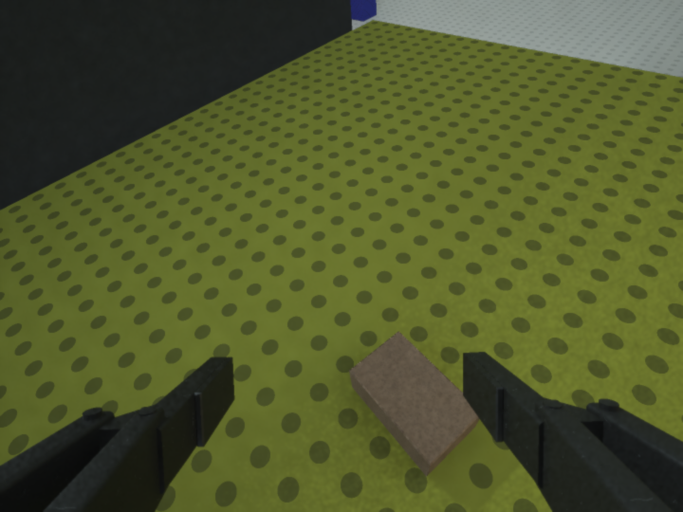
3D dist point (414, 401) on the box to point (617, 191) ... 0.272 m.
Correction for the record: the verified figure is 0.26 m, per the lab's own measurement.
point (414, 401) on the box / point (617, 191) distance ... 0.26 m.
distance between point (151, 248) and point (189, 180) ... 0.094 m.
